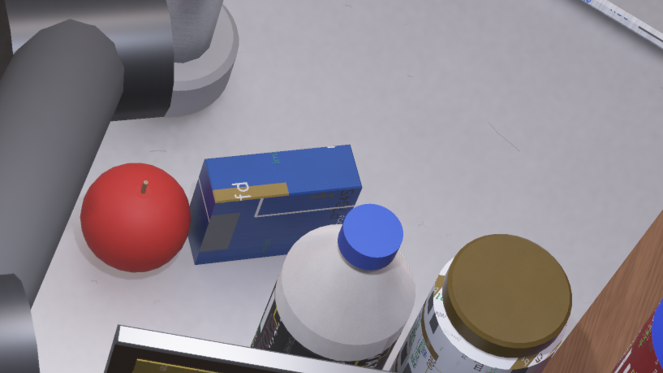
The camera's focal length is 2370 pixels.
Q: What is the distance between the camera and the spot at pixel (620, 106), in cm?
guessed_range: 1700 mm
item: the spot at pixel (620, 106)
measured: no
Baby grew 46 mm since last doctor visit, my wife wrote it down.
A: The depth is 144.6 centimeters.
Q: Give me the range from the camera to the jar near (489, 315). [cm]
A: The depth is 119.2 centimeters.
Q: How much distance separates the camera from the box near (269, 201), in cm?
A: 127.9 centimeters.
